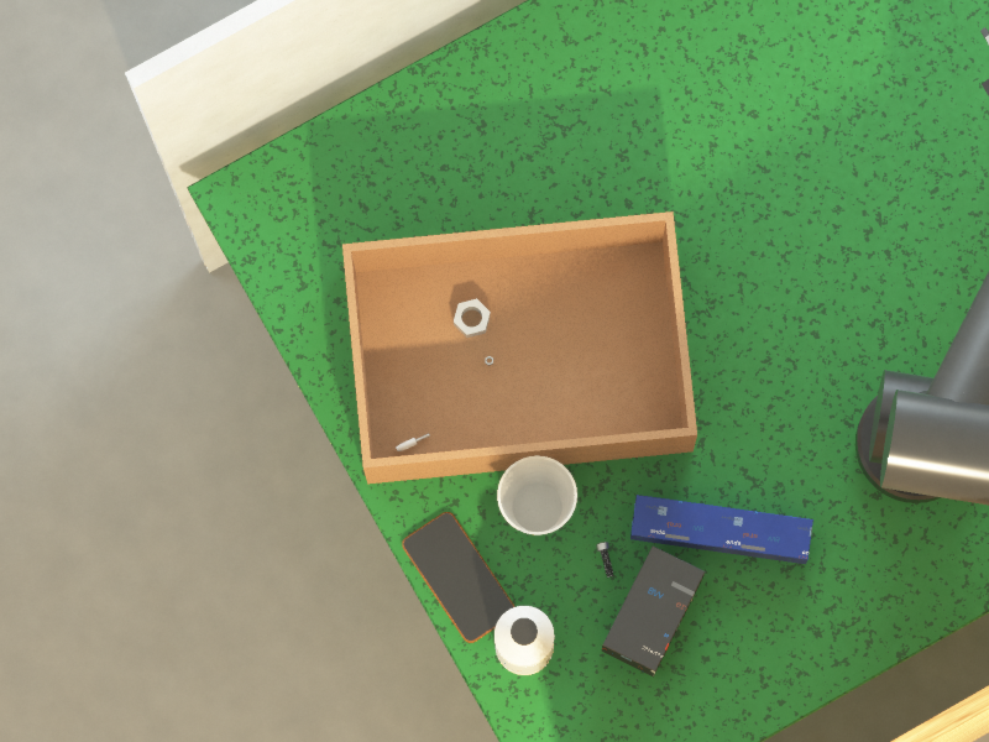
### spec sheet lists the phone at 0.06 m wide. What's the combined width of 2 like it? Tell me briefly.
Going by the figure you gave, it's 0.12 m.

